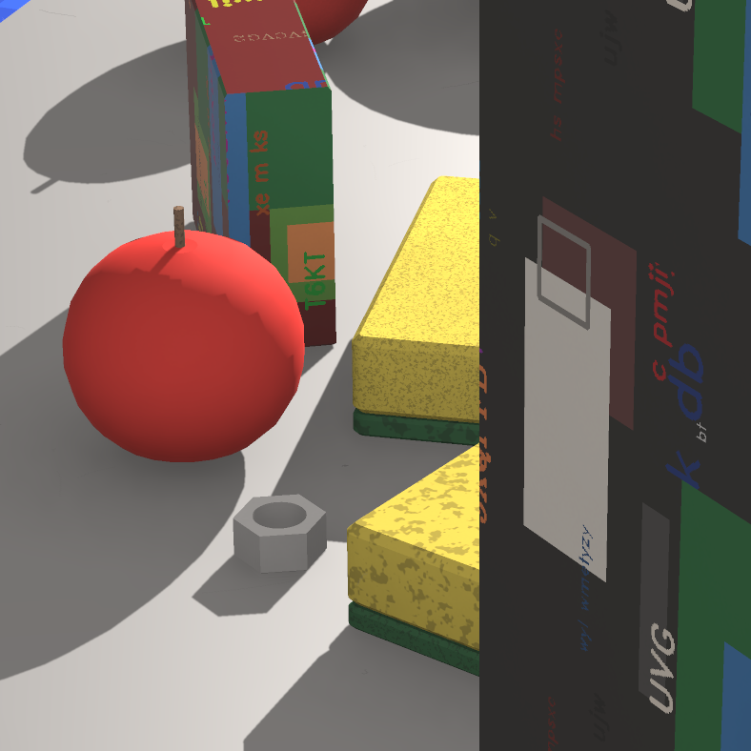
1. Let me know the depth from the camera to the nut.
89.5 centimeters.
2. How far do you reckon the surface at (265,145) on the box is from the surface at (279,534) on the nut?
12.6 centimeters.
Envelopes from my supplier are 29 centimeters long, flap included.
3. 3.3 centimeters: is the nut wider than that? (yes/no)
No.
